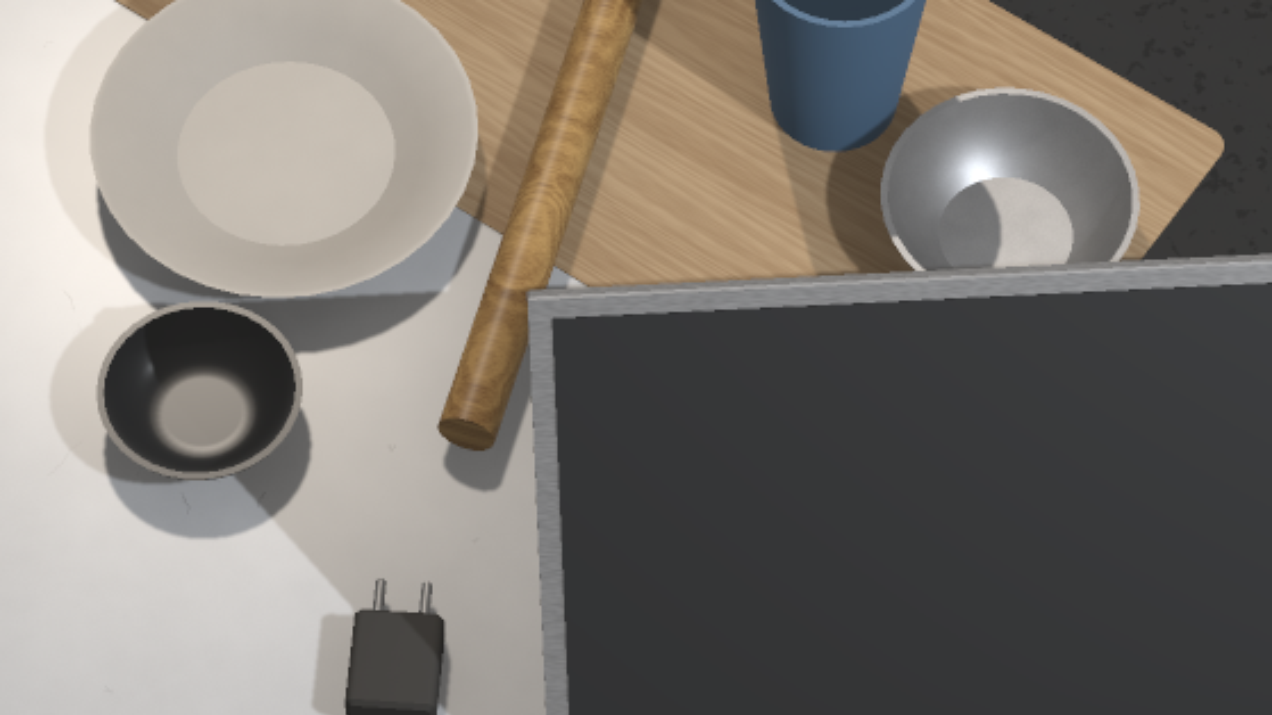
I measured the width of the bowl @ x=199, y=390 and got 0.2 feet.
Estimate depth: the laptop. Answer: 5.5 feet
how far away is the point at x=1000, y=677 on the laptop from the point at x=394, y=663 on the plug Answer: 0.6 feet
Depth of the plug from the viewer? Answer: 5.5 feet
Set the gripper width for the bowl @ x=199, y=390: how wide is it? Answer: 0.2 feet
